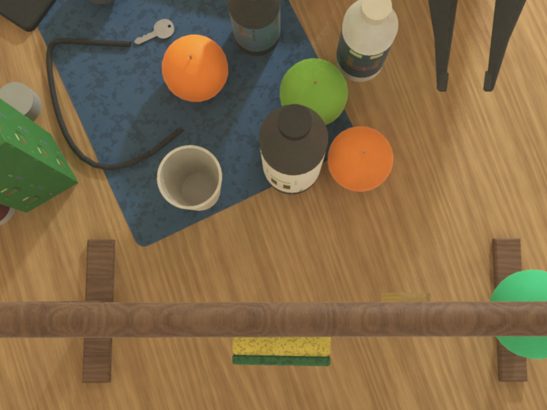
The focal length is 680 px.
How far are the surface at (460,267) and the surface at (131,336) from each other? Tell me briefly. approx 0.475 meters
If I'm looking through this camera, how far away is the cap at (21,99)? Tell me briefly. Roughly 0.784 meters from the viewpoint.
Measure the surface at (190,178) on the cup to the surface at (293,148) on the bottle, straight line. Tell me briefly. Around 0.209 meters.
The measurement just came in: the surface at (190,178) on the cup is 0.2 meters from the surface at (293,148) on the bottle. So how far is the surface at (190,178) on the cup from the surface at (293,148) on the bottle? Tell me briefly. 0.2 meters
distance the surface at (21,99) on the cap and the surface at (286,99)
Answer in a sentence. I get 0.293 meters.
